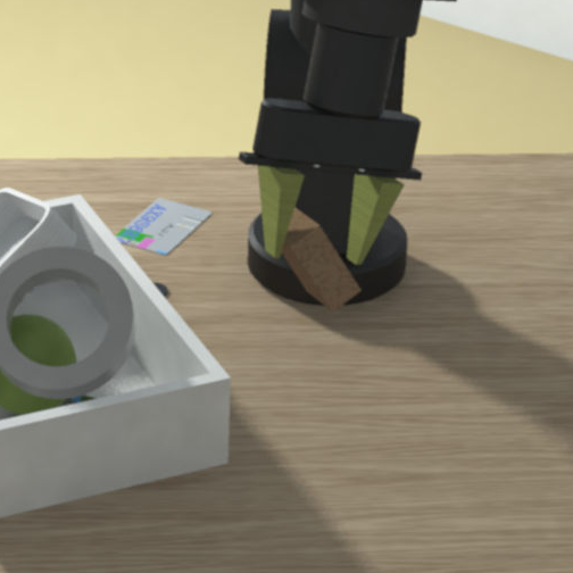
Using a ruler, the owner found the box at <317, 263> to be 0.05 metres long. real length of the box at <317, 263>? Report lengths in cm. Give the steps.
Physical size = 5.0 cm, as given
So the length is 5.0 cm.
